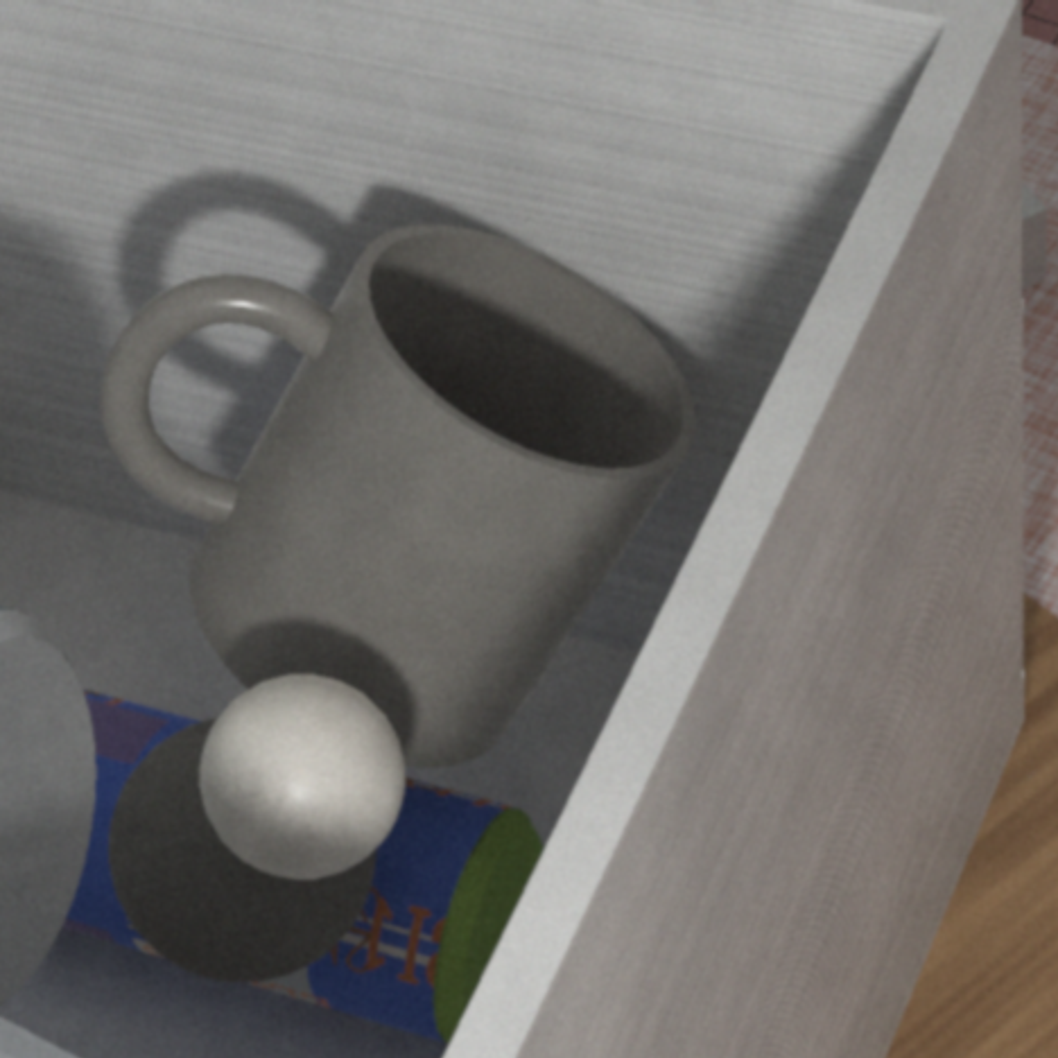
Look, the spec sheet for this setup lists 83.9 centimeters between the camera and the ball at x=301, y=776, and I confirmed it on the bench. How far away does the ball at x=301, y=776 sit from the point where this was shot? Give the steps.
Distance = 83.9 cm (your figure)
No estimate is needed, so the answer is 83.9 cm.
